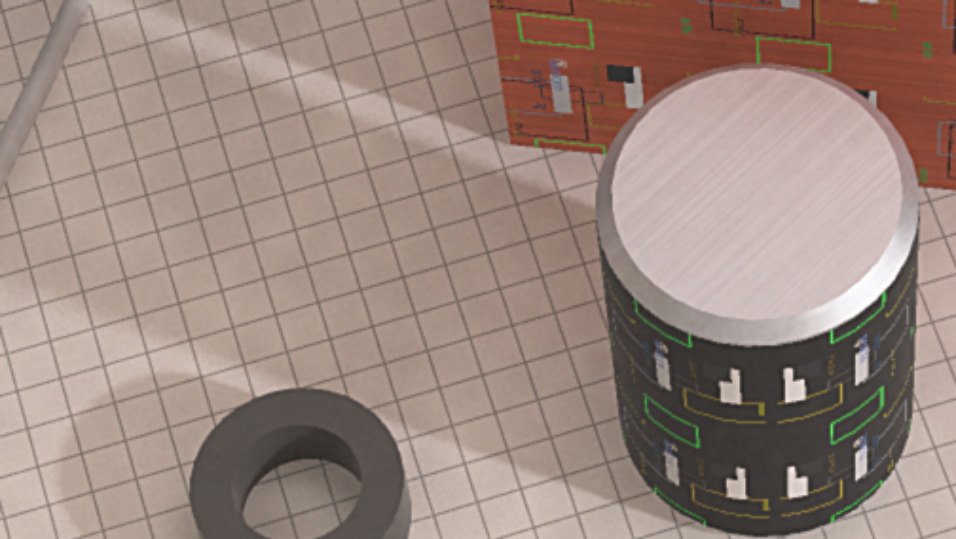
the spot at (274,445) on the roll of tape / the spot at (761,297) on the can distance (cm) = 15.8
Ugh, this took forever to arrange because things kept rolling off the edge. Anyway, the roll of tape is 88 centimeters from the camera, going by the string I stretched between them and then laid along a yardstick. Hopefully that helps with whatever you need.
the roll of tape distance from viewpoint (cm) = 88
